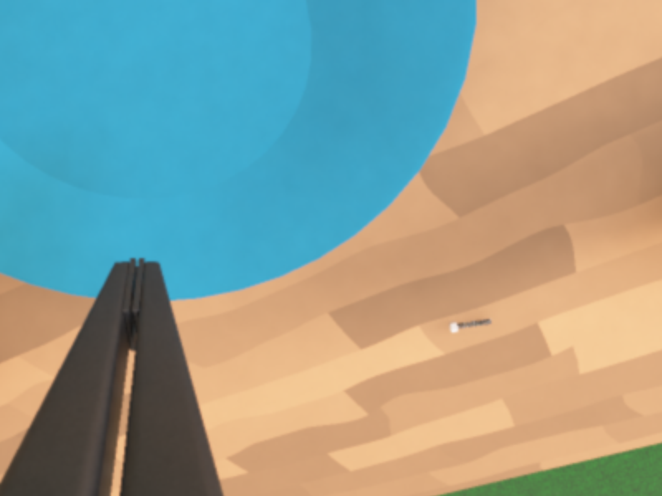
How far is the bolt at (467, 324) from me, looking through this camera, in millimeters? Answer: 322 mm
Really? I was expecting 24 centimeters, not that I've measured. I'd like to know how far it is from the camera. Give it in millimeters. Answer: 322 mm
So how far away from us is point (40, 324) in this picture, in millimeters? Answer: 274 mm
